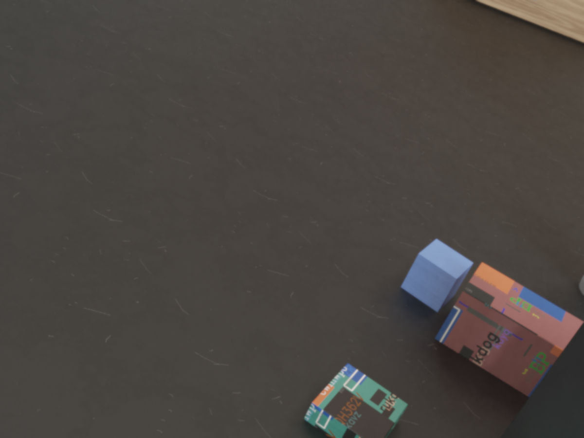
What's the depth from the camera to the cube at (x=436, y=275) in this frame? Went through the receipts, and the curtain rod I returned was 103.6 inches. Estimated at 35.8 inches.
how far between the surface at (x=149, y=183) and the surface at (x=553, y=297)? My estimate is 21 inches.
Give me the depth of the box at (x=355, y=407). Around 28.3 inches.
